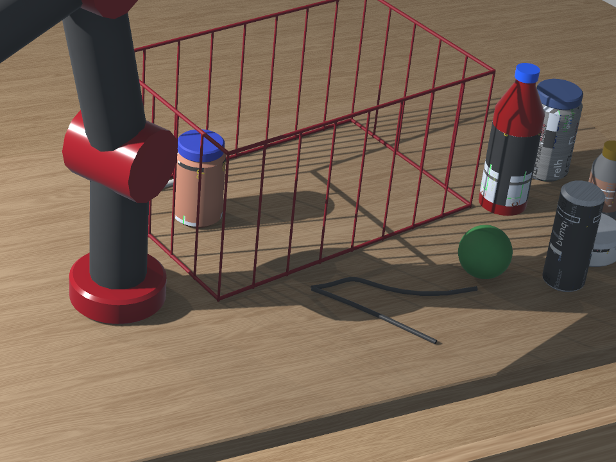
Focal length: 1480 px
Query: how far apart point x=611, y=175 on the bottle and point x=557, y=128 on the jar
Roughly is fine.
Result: 0.1 m.
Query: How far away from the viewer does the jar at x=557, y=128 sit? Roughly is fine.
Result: 2 m.
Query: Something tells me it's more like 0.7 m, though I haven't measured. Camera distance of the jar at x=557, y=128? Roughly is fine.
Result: 2 m.
